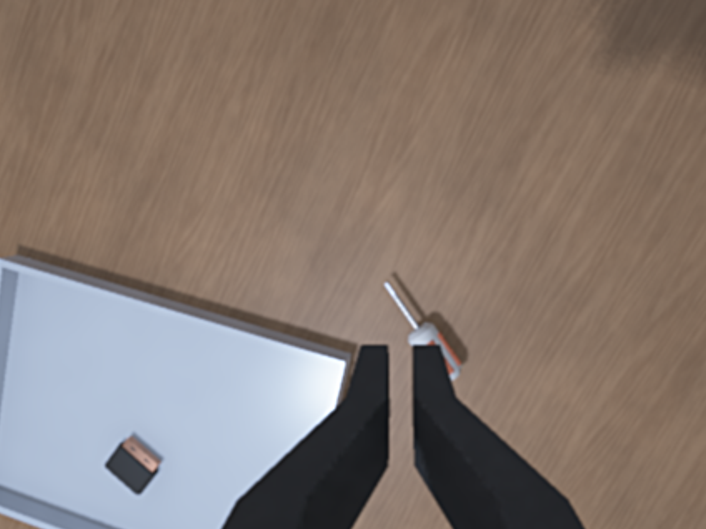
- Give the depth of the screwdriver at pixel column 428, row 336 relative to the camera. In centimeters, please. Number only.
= 36.4
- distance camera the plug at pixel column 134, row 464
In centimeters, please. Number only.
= 44.3
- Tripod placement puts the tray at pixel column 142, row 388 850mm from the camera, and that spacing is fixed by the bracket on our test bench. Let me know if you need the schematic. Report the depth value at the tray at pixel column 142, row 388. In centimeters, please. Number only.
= 85
